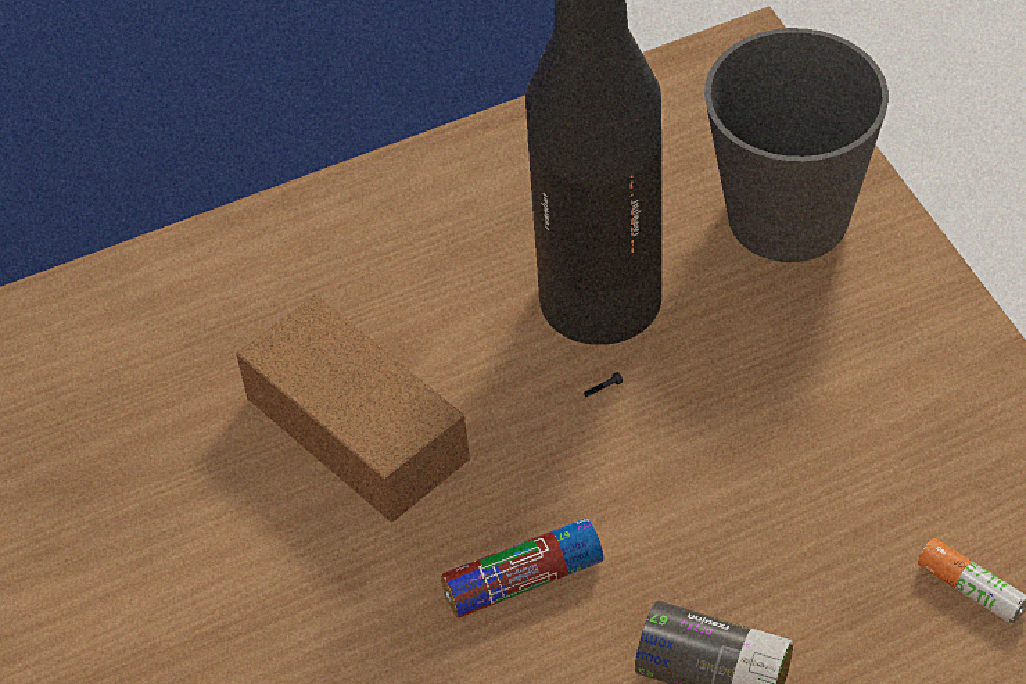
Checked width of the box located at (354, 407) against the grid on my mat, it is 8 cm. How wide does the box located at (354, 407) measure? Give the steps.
Real size = 8.0 cm (your figure)
There's nothing to calculate: the width is 8.0 cm.
